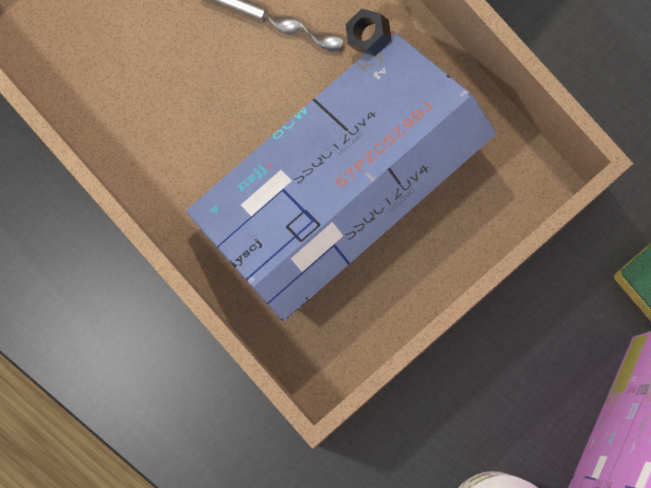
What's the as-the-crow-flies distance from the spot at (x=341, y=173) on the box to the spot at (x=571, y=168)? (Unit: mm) 173
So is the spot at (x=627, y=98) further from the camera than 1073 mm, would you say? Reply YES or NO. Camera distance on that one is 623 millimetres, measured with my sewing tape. NO
